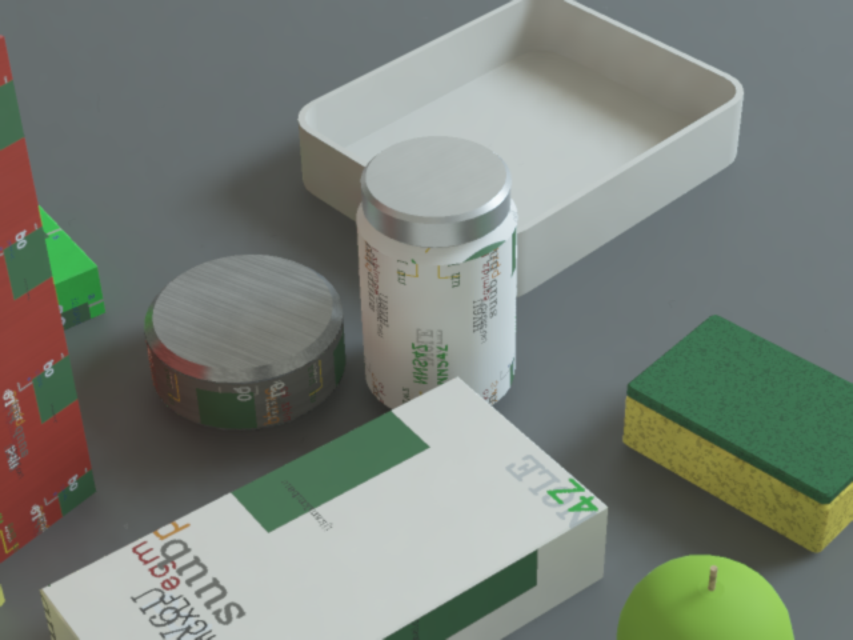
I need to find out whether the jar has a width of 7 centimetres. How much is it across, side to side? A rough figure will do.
6 centimetres
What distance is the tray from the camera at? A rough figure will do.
90 centimetres
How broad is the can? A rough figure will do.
8 centimetres
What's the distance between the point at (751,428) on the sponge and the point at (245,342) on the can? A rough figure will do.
21 centimetres
